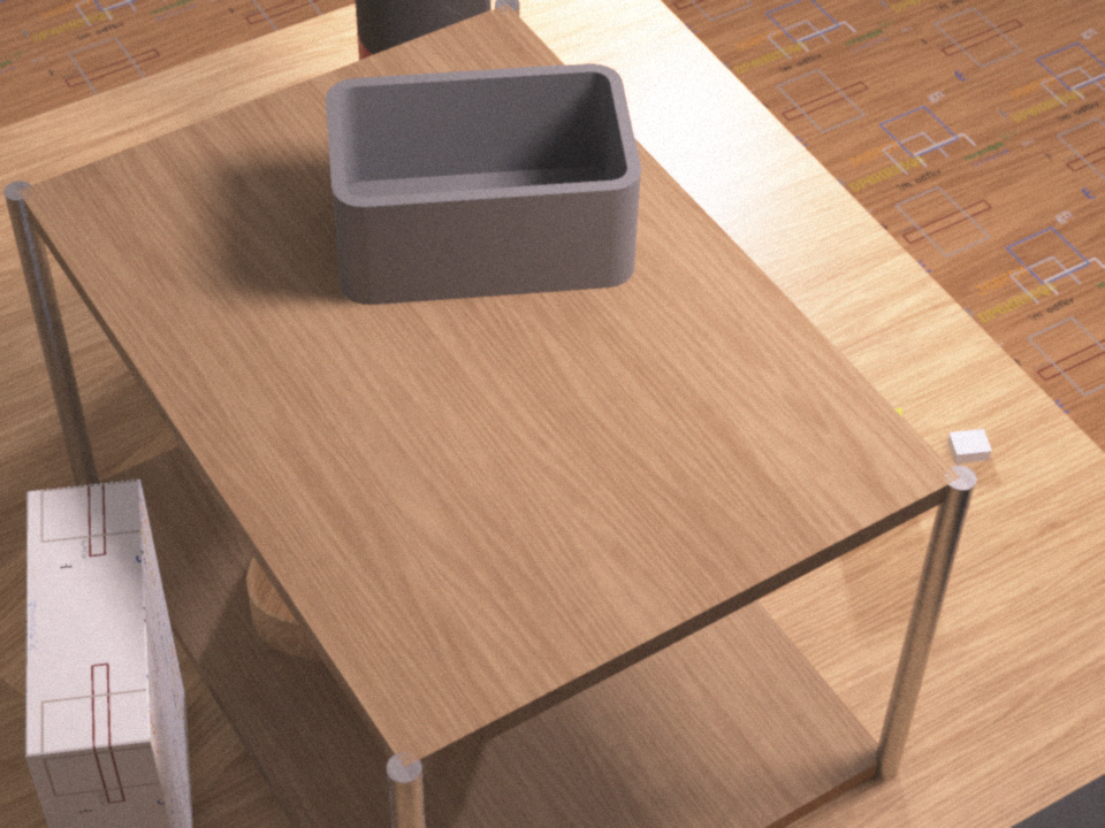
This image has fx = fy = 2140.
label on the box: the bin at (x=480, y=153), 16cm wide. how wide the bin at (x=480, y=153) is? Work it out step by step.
Real span ≈ 16.0 cm (given)
So the width is 16.0 cm.
